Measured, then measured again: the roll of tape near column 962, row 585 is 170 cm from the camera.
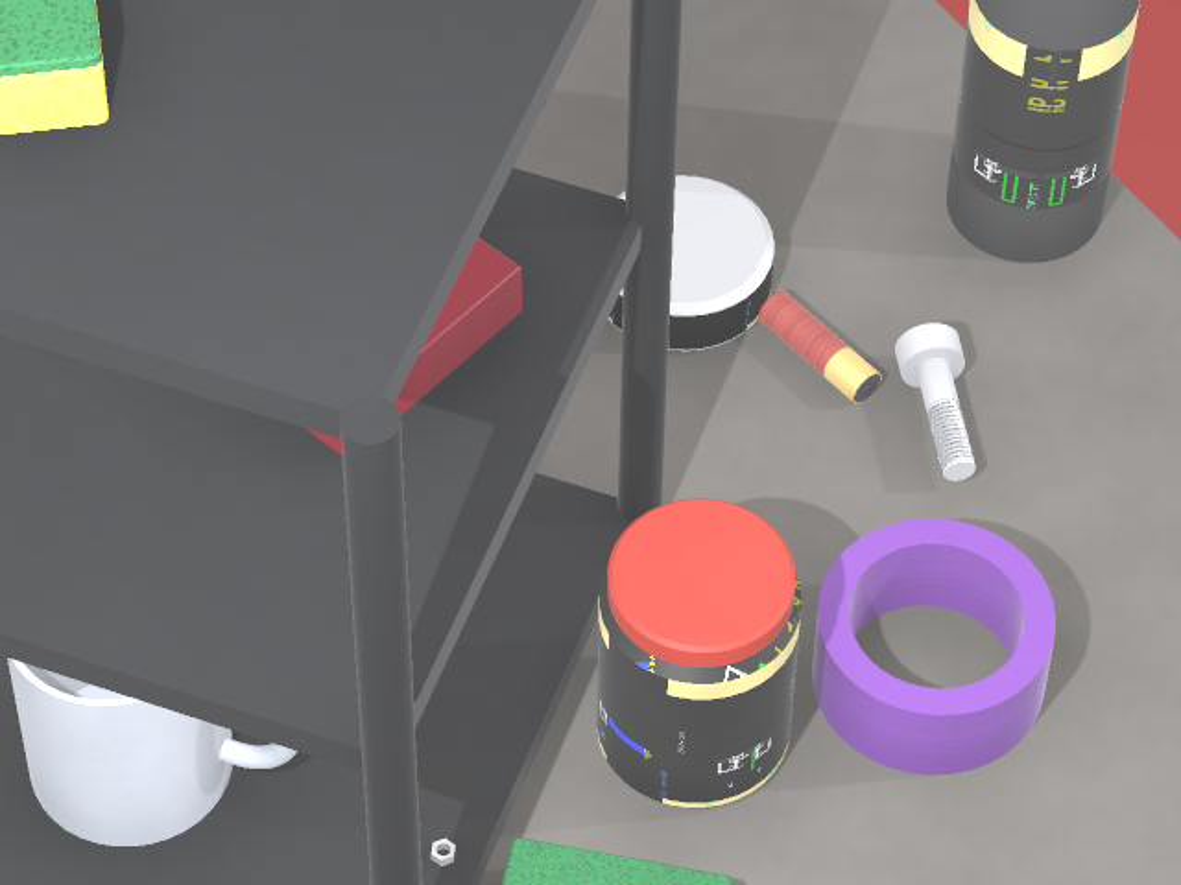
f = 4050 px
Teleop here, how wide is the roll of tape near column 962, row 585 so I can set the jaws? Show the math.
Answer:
Depth = 170.0 cm (your figure)
Edge pixels: (817, 635), (1048, 658)
Apparent span = √((1048 − 817)² + (658 − 635)²) = 232 px
Real span = depth × apparent span / focal length = 170.0 × 232 / 4050 = 9.7 cm
